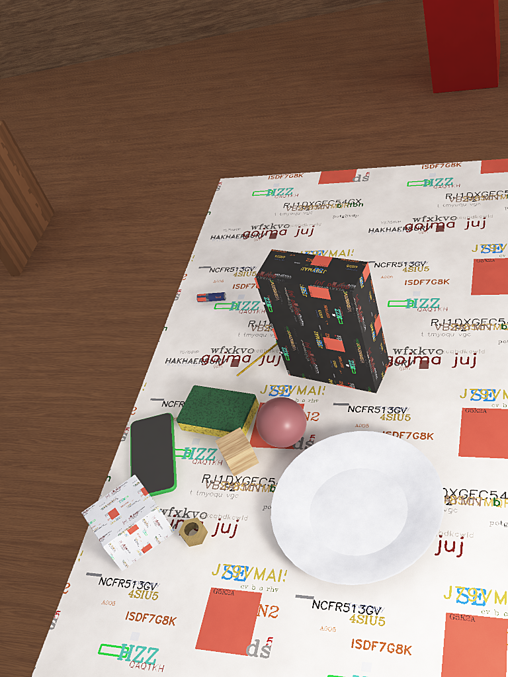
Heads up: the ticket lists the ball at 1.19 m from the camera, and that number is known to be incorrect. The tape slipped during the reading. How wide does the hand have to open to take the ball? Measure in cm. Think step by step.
Depth ≈ 117.0 cm
Edges: (256, 422), (305, 422)
Size in the image = 305 − 256 = 49 px
Focal length ≈ 830 px
Real size = depth × size in the image ÷ focal length = 117.0 × 49 ÷ 830 = 6.9 cm
